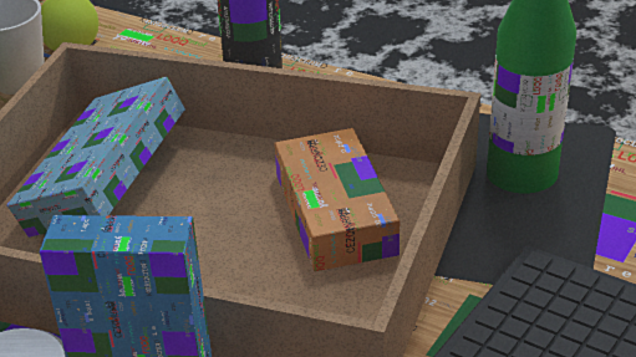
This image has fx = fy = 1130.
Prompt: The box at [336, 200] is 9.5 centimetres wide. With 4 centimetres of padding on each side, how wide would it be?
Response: 17.5 centimetres

